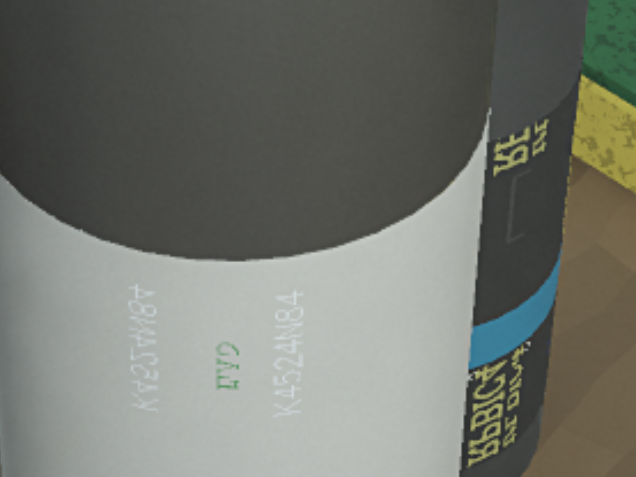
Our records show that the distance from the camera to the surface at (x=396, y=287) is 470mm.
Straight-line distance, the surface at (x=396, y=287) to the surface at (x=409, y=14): 61mm.
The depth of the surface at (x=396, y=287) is 470mm.
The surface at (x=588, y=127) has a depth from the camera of 724mm.
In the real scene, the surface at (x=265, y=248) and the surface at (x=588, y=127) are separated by 289mm, point to point.
